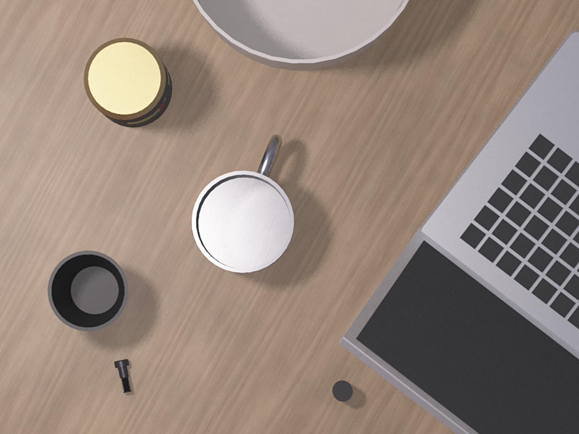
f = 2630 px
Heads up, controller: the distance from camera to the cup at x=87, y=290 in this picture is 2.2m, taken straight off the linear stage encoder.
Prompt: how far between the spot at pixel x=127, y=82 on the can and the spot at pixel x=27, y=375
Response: Taking depth into account, the spot at pixel x=127, y=82 on the can and the spot at pixel x=27, y=375 are 0.28m apart.

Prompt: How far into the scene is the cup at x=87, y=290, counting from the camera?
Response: The depth at the cup at x=87, y=290 is 2.2m.

